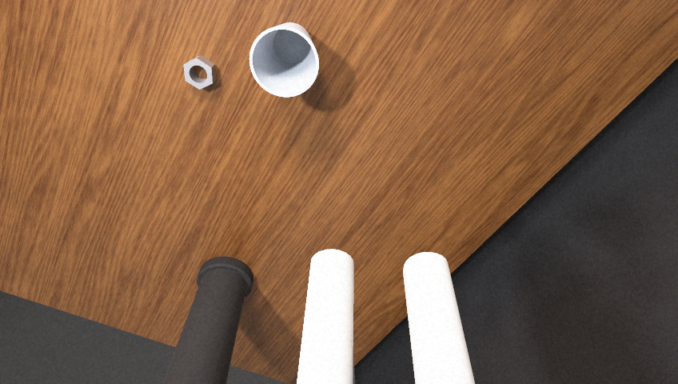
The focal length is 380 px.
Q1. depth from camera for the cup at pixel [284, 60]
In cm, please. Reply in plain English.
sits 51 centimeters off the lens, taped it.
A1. No need to estimate: it's 51 cm.

